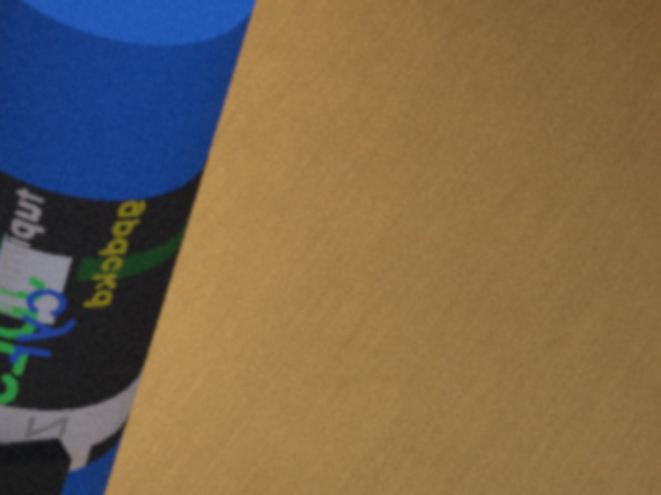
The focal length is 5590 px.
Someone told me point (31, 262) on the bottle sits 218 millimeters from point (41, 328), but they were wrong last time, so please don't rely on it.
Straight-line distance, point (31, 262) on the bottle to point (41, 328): 17 millimeters.
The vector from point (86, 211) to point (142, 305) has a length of 35 millimeters.
